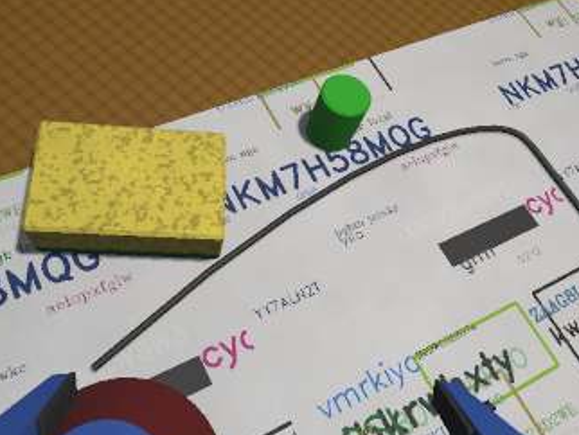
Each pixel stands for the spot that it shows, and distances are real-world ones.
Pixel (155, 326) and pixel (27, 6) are 24 centimetres apart.
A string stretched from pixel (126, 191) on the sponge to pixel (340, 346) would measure 15 centimetres.
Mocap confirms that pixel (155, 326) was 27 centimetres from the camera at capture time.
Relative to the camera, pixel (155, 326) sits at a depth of 27 centimetres.
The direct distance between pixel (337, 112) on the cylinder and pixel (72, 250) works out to 17 centimetres.
